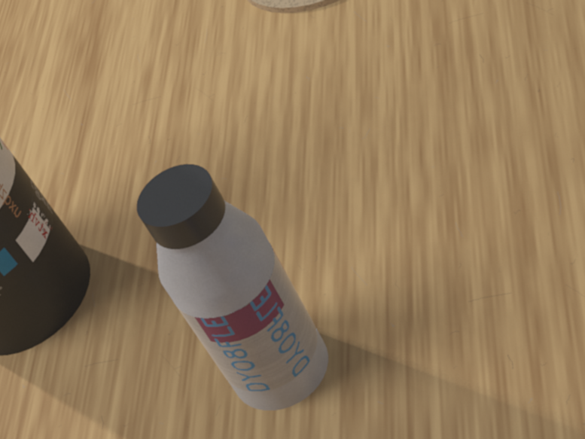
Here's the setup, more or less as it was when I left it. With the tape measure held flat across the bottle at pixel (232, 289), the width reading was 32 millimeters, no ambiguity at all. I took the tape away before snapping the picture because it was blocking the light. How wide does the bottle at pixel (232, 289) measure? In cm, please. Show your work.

Real size = 3.2 cm (from the question)
So the width is 3.2 cm.
